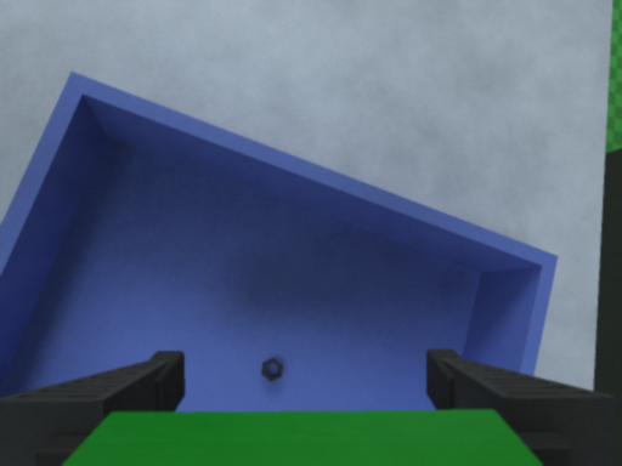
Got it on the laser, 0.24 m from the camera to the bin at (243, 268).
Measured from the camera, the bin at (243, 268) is 0.24 m away.
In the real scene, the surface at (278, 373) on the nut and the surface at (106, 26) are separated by 0.196 m, point to point.
